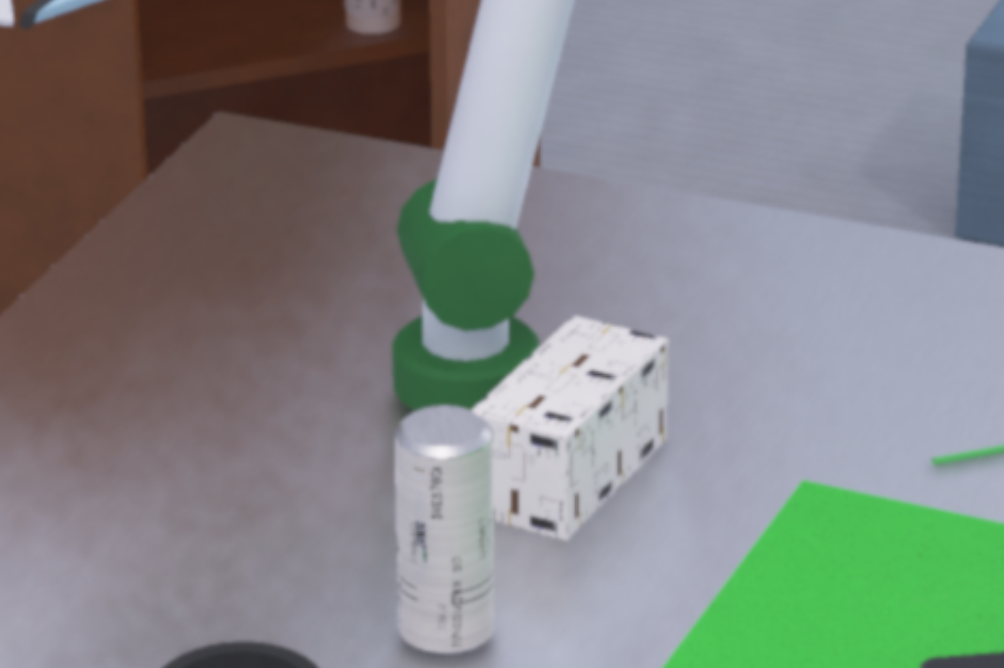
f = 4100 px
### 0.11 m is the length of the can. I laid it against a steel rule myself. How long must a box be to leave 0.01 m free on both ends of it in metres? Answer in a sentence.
That comes to 0.13 m.

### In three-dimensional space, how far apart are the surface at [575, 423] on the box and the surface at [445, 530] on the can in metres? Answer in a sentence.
It comes to 0.12 m.

